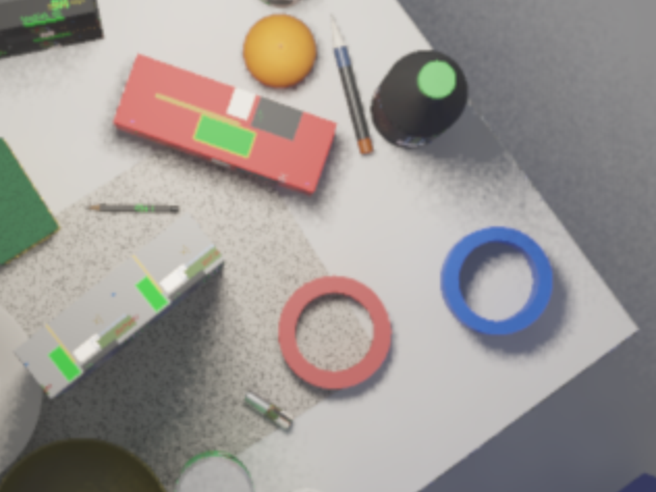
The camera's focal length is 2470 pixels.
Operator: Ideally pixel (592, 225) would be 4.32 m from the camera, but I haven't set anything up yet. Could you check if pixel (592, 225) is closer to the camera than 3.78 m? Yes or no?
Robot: Yes
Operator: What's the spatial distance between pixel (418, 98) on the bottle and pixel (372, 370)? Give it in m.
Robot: 0.32 m
